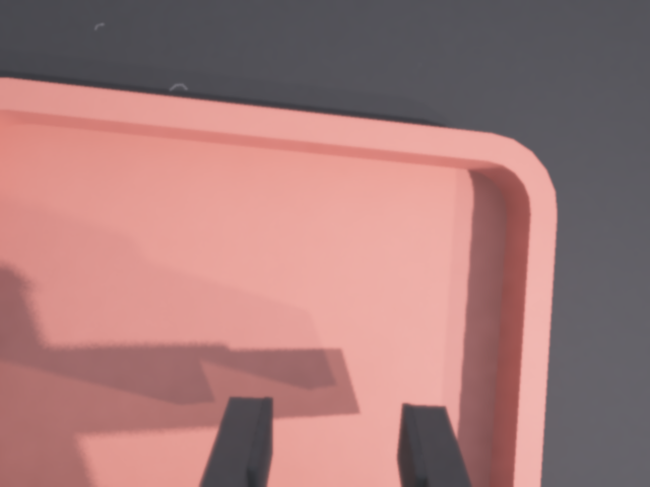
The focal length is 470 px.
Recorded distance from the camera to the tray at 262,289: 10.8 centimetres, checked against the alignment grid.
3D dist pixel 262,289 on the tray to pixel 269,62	5.4 centimetres
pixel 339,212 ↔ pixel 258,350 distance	3.7 centimetres
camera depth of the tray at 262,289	10.8 centimetres
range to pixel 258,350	10.8 centimetres
